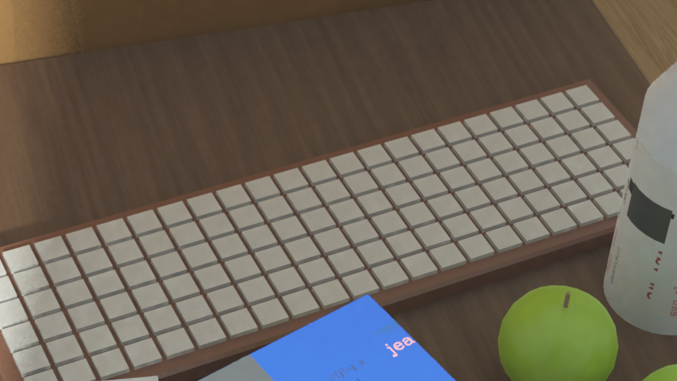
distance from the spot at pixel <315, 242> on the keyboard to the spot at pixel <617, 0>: 1564 millimeters.
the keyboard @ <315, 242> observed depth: 1009 millimeters.
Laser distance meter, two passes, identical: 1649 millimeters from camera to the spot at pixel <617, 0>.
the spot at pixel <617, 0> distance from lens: 1649 millimeters.
